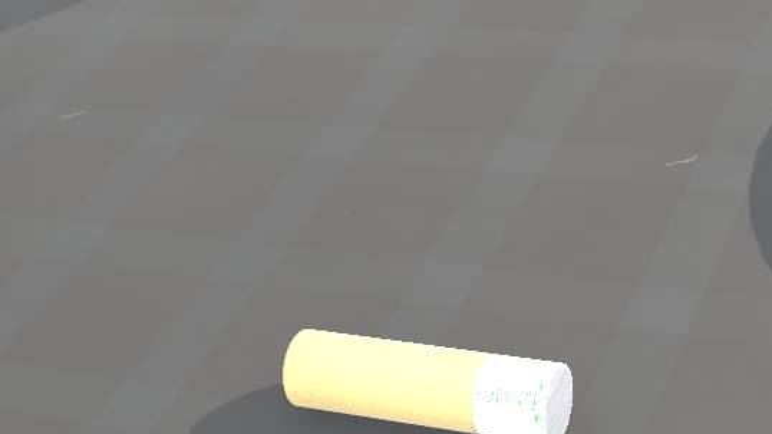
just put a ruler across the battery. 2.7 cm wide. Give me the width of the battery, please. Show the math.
Real size ≈ 2.7 cm, as given
Answer: 2.7 cm
